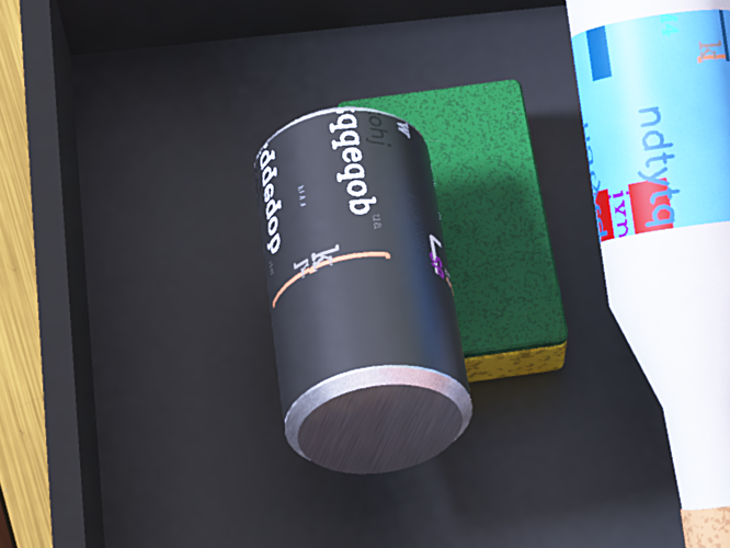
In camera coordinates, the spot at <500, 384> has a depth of 37.9 inches.
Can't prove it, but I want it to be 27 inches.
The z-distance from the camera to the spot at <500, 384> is 37.9 inches.
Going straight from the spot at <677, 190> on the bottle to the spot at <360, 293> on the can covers 4.6 inches.
